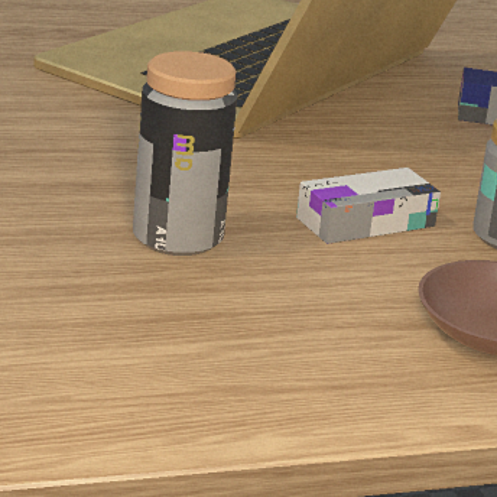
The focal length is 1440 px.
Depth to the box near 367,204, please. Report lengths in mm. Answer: roughly 1070 millimetres
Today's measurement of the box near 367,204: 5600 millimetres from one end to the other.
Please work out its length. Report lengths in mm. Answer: About 111 millimetres, going by the photo. Is 5600 millimetres a typo?
